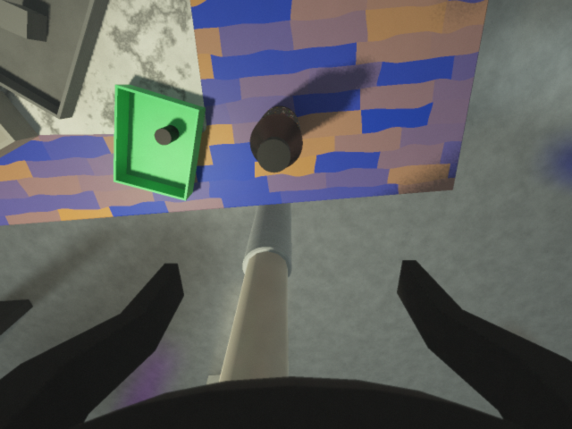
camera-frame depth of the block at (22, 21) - 32cm
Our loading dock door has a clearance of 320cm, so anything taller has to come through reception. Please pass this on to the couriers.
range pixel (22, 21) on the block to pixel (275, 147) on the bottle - 36cm
